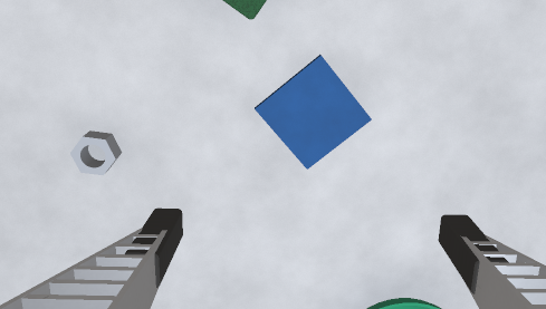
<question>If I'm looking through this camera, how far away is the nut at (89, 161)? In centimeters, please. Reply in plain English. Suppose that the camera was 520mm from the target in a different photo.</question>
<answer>Close to 38.2 centimetres.</answer>
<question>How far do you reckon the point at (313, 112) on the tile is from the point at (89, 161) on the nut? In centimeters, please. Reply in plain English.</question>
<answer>Around 19.5 centimetres.</answer>
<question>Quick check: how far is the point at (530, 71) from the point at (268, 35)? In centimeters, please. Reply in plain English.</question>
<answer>Looks like 23 centimetres.</answer>
